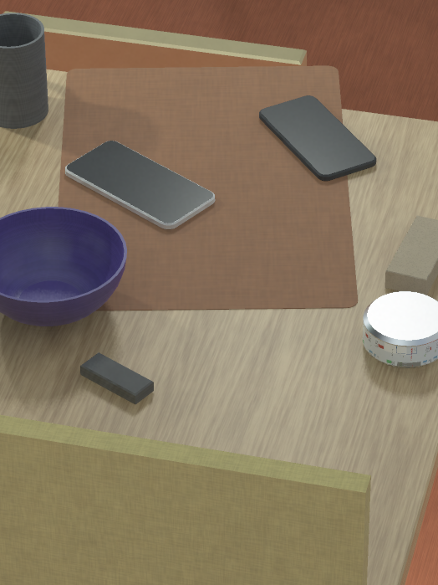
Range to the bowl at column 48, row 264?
Around 2.69 m.

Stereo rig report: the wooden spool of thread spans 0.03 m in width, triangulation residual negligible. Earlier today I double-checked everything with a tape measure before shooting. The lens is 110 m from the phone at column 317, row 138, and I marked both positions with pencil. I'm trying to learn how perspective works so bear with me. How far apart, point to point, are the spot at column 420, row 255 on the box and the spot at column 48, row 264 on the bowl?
Around 0.38 m.

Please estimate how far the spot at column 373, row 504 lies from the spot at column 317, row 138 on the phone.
Around 0.58 m.

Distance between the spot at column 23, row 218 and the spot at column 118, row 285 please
Around 0.12 m.

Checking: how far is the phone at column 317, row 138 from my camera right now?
That 110 m doesn't fit this picture. I'd estimate 2.87 m.

